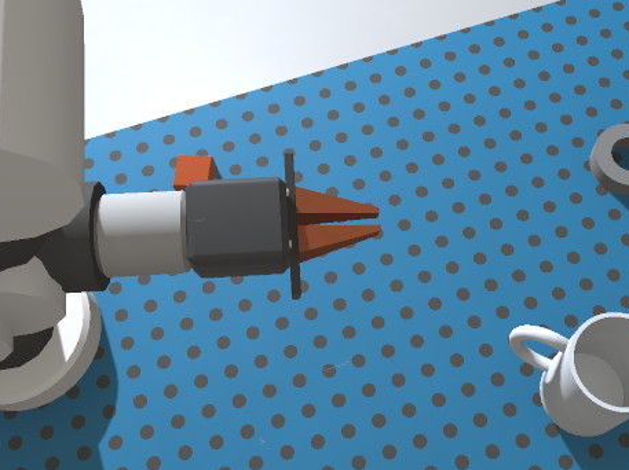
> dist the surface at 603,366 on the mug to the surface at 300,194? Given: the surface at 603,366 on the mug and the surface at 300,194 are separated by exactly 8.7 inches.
8.7 inches
